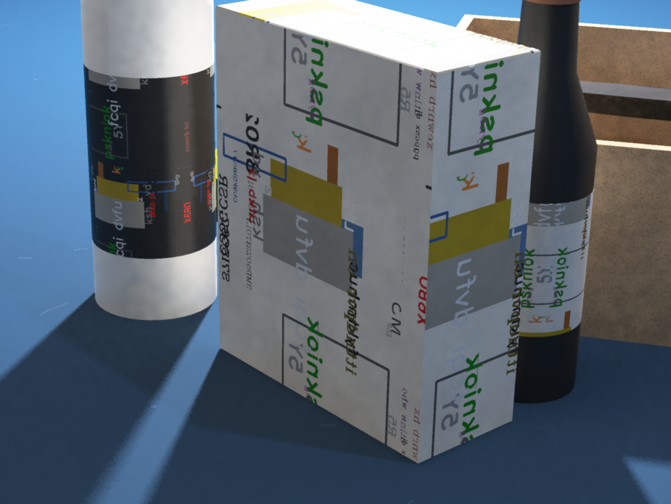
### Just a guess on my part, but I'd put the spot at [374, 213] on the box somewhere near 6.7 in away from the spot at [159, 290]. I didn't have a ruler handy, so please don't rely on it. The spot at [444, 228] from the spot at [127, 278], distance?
Approx. 10 in.

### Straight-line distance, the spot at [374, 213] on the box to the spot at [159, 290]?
Approx. 8.2 in.

